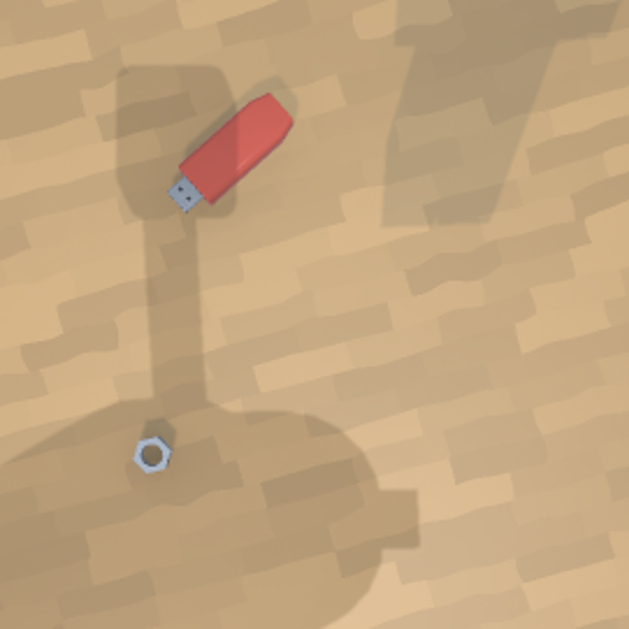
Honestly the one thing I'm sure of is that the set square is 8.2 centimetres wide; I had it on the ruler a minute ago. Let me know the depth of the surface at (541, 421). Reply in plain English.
Depth: 21.2 centimetres.

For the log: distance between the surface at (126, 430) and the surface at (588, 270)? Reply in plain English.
They're about 14.6 centimetres apart.

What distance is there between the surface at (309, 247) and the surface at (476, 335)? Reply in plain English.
The distance is about 5.6 centimetres.

